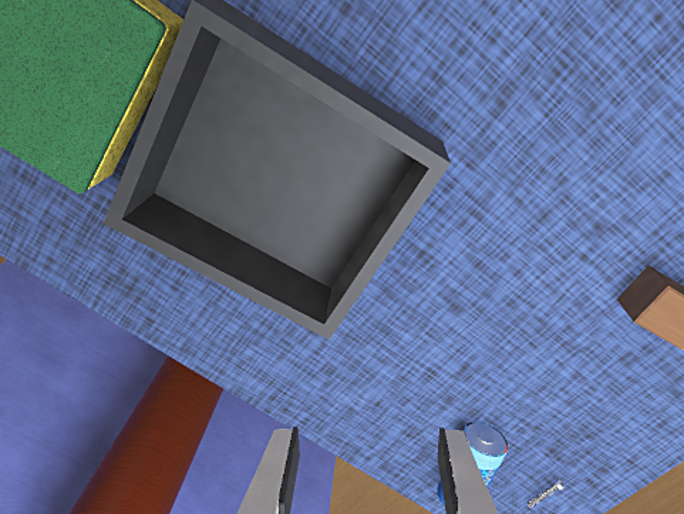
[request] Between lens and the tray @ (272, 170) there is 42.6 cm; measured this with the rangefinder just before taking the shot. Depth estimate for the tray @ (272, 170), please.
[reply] 42.6 cm
